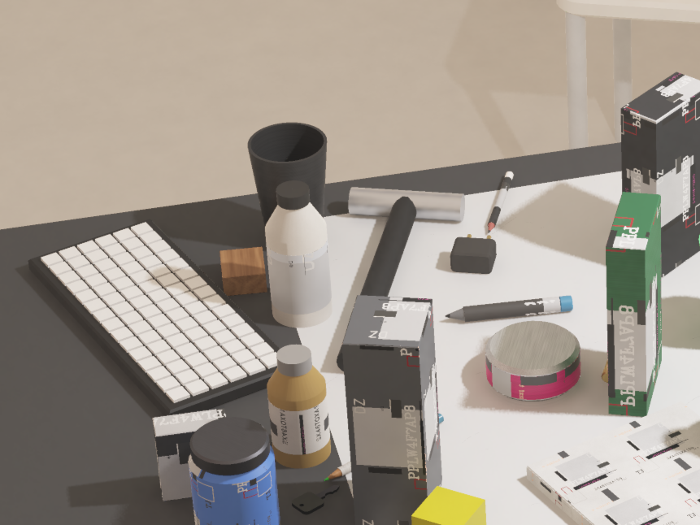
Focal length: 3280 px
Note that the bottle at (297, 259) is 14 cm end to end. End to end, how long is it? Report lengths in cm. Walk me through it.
True size ≈ 14.0 cm (from the question)
No estimate is needed, so the answer is 14.0 cm.
